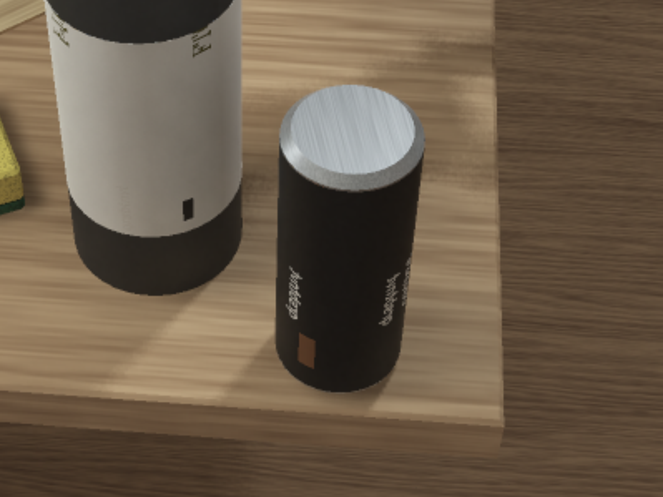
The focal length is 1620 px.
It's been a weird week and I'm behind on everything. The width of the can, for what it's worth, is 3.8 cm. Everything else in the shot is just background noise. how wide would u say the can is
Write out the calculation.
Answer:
Real span = 3.8 cm (given)
So the width is 3.8 cm.
